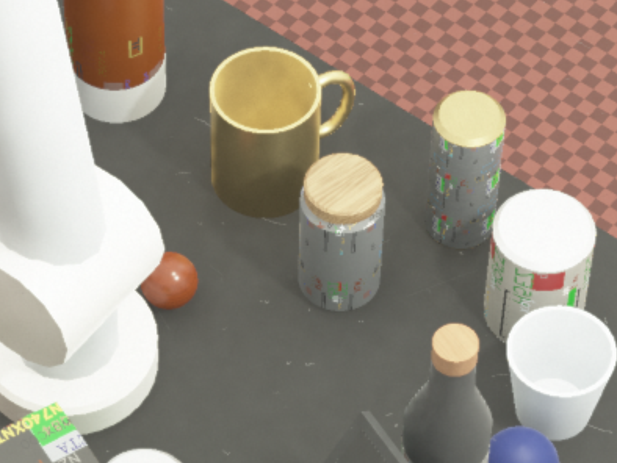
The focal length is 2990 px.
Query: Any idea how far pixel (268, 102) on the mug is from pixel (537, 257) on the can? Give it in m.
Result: 0.28
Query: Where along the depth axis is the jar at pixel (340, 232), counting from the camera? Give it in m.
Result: 2.15
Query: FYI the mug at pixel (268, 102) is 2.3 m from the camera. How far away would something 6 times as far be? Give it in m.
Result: 13.8
